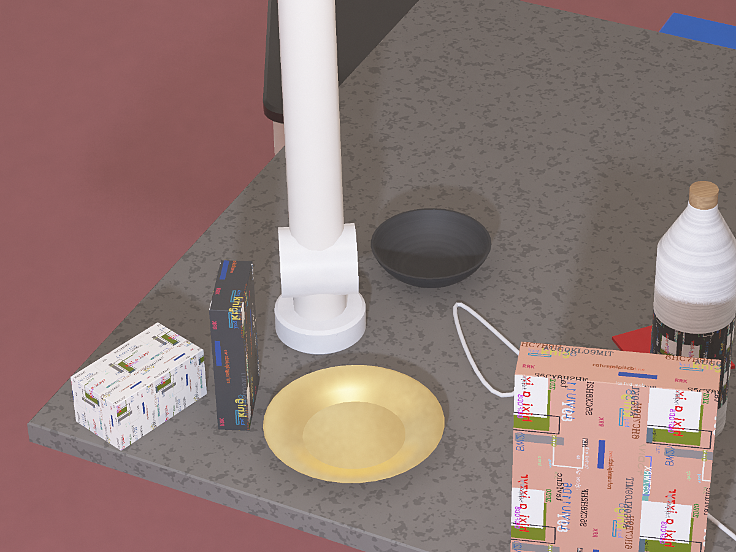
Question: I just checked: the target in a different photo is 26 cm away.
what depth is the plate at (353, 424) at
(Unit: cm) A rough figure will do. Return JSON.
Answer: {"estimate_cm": 259}

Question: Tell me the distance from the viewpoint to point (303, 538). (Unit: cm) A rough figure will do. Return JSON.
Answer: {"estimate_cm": 364}

